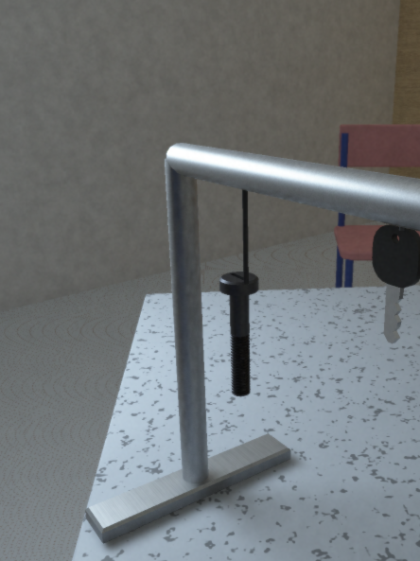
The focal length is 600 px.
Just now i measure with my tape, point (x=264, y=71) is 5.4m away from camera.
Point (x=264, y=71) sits 5.4m from the camera.
